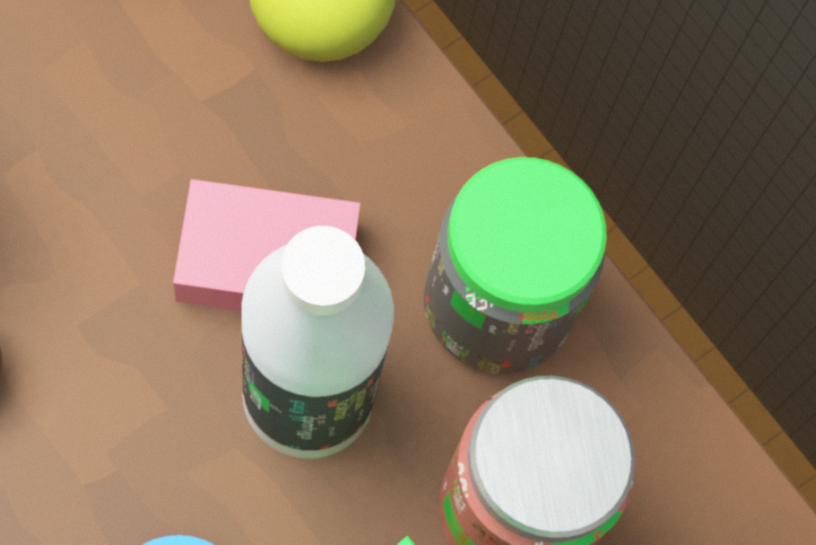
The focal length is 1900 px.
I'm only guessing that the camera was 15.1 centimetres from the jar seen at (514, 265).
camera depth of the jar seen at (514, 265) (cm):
77.3
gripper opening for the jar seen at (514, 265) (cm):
6.7
